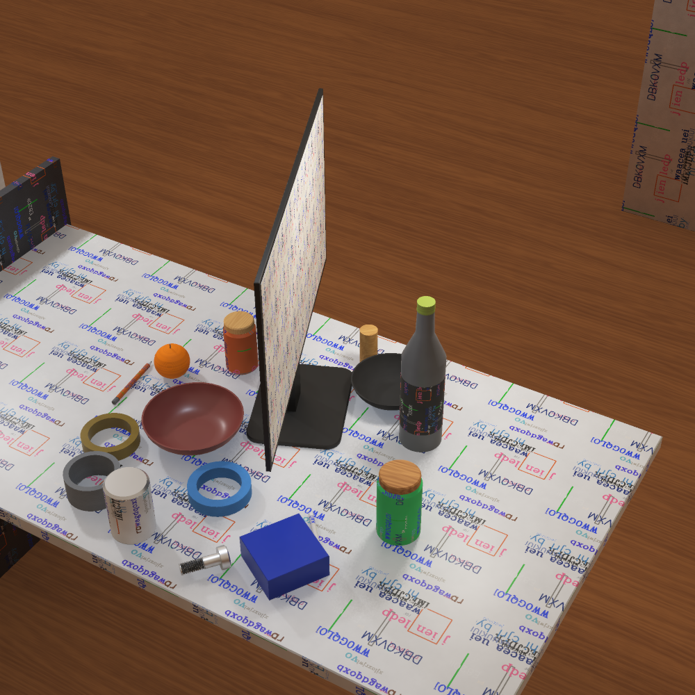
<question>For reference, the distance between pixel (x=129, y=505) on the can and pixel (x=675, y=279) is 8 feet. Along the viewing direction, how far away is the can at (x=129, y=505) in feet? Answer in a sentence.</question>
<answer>The can at (x=129, y=505) has a depth from the camera of 6.3 feet.</answer>
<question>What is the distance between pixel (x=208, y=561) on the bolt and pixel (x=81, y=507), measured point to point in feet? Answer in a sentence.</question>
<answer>Measured in 3D, the distance from pixel (x=208, y=561) on the bolt to pixel (x=81, y=507) is 0.9 feet.</answer>
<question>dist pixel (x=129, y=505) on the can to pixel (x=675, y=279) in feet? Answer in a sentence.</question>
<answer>A straight line from pixel (x=129, y=505) on the can to pixel (x=675, y=279) would be 8 feet long.</answer>
